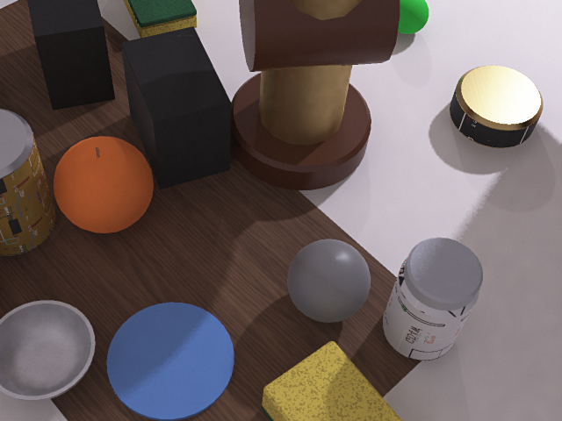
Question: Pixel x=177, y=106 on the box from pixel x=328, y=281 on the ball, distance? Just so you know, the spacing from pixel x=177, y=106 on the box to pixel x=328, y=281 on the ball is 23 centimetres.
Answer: Straight line: 23 centimetres.

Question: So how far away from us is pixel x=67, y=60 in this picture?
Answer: The depth is 86.7 centimetres.

